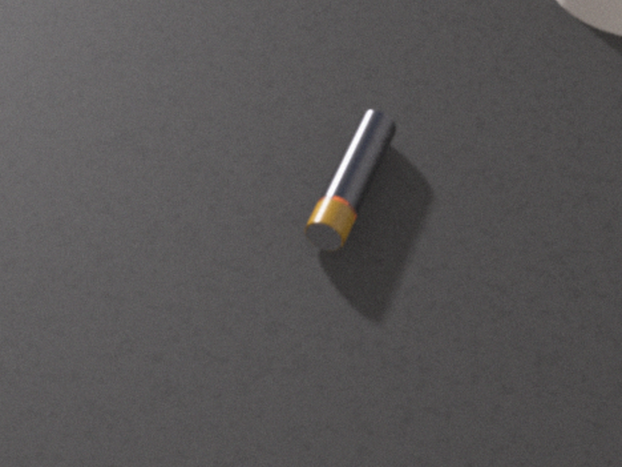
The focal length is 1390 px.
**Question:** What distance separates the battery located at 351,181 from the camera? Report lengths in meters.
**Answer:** 0.359

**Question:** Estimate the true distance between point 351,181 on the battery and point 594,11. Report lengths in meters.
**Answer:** 0.104

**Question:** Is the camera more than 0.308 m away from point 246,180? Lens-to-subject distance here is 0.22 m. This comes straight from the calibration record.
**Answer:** Nope.

